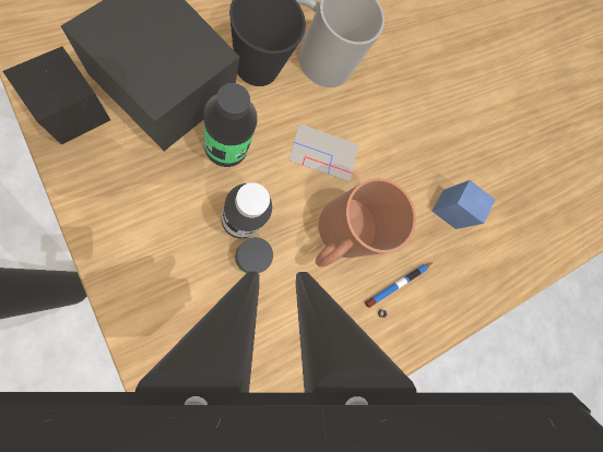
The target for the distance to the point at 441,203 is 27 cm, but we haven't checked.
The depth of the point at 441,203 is 47 cm.
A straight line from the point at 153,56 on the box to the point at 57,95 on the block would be 10 cm long.
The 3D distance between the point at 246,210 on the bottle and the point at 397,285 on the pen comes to 24 cm.
